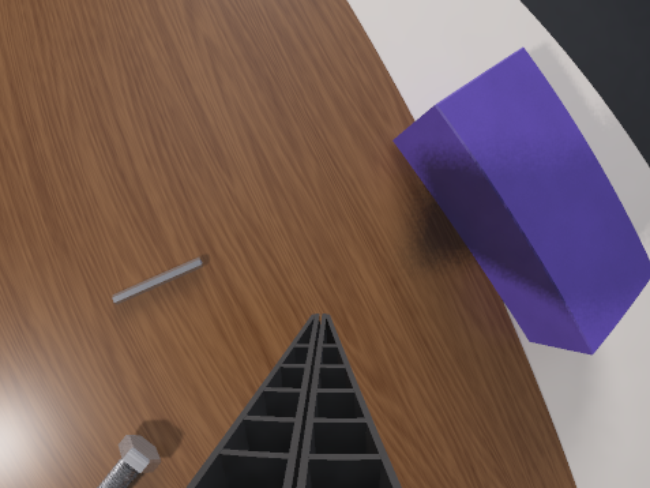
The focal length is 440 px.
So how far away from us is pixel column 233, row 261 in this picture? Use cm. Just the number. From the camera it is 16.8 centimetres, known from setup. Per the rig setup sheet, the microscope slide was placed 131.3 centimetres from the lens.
16.8
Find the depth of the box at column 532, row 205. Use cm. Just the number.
14.3
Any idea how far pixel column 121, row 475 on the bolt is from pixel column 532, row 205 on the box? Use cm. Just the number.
18.3
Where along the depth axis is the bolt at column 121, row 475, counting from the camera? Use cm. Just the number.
14.3
